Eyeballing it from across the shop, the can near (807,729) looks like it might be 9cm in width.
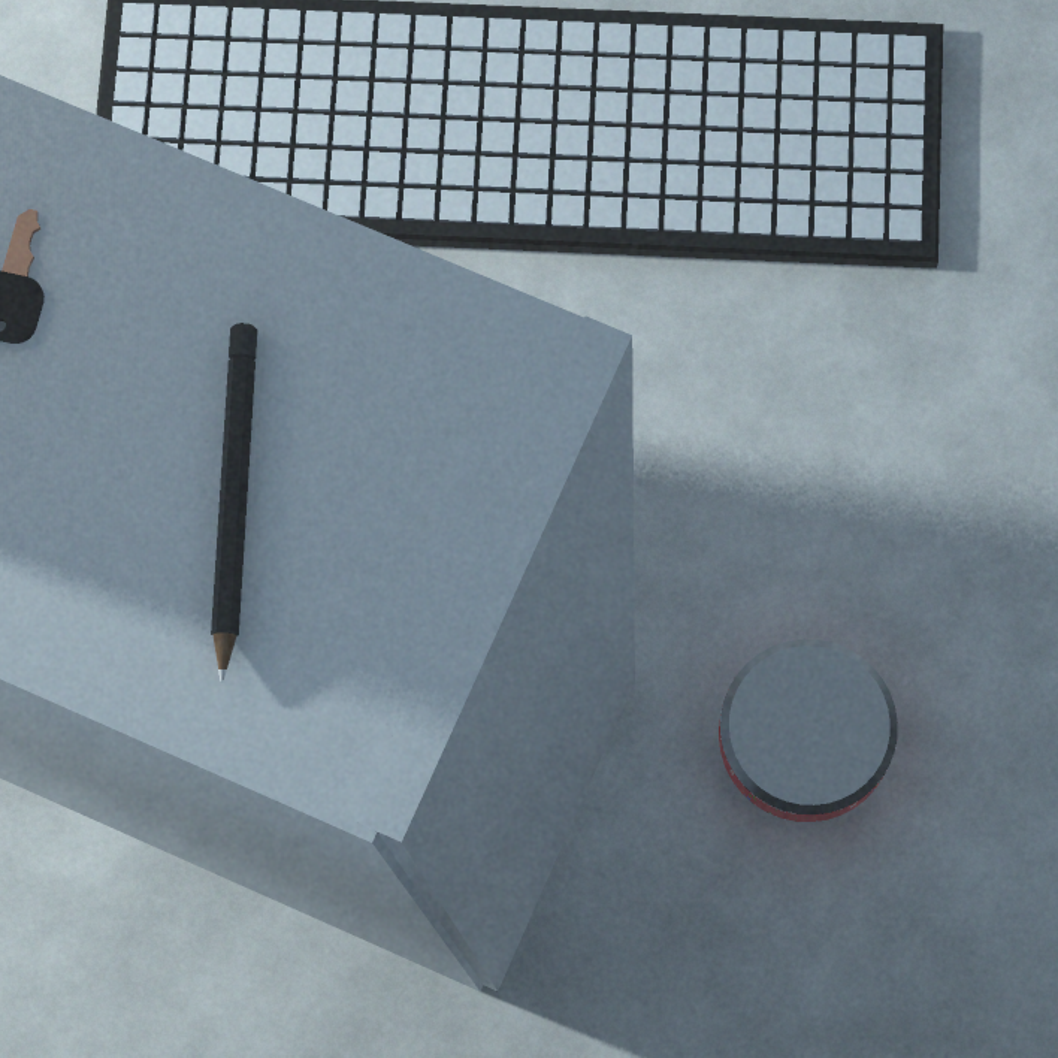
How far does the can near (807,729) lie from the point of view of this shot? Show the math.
True size ≈ 8.5 cm
Opposite edges: (719, 730), (897, 730)
Size in the image = 897 − 719 = 178 px
Focal length ≈ 2840 px
Distance = focal length × true size / size in the image = 2840 × 8.5 / 178 = 135.6 cm
